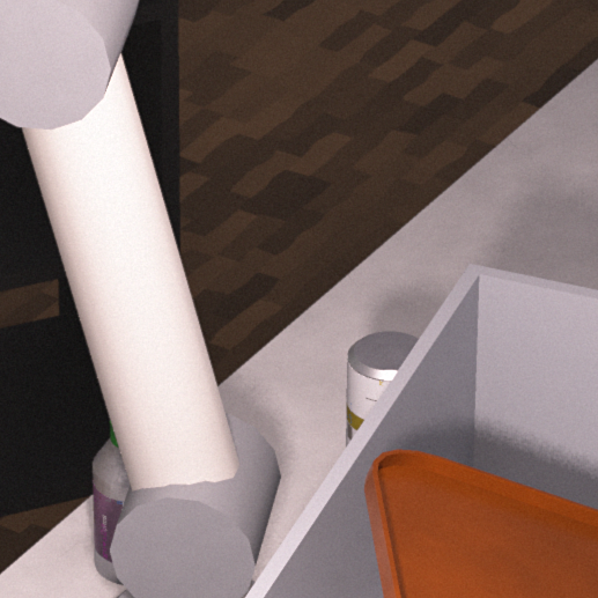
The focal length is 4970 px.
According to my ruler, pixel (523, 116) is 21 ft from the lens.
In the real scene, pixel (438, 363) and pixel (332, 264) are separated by 6.7 ft, point to point.
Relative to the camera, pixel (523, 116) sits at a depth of 21 ft.
